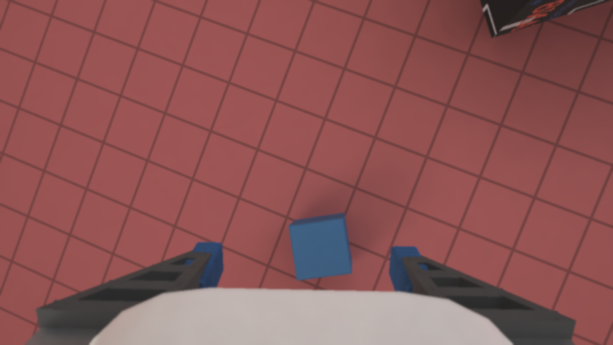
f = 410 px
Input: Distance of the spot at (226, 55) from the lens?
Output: 18.1 centimetres
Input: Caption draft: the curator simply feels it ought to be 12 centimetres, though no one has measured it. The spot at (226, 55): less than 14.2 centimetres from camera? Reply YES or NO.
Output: NO
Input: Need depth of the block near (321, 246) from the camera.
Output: 15.5 centimetres
